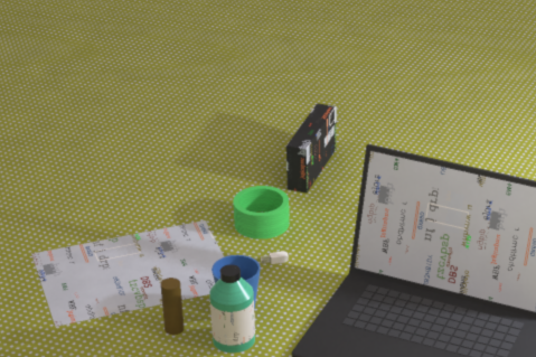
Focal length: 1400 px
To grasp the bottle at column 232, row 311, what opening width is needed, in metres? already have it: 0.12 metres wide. 0.12 metres
